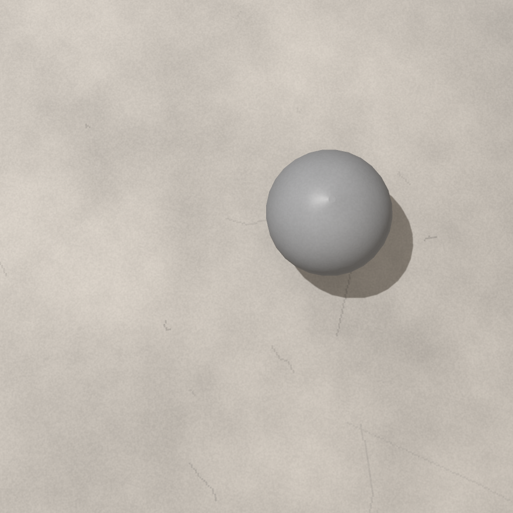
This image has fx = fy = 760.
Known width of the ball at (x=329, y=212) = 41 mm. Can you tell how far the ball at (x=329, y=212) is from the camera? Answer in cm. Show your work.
True size = 4.1 cm (given)
Opposite edges: (272, 240), (385, 184)
Size in pixels = √((385 − 272)² + (240 − 184)²) = 126 px
Depth = focal length × true size ÷ size in pixels = 760 × 4.1 ÷ 126 = 24.7 cm
